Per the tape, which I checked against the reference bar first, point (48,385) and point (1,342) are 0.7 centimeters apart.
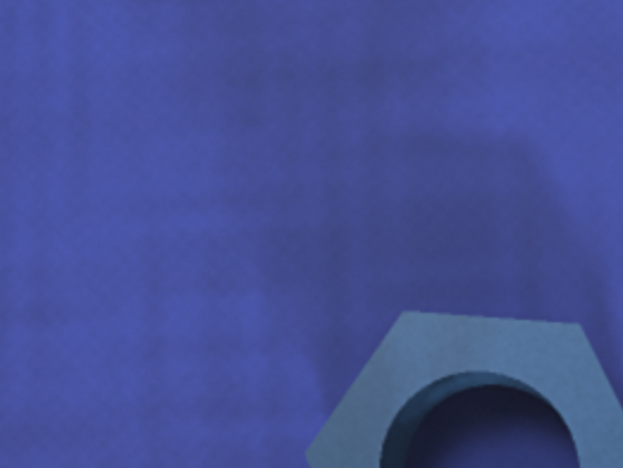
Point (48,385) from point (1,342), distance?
0.7 centimeters
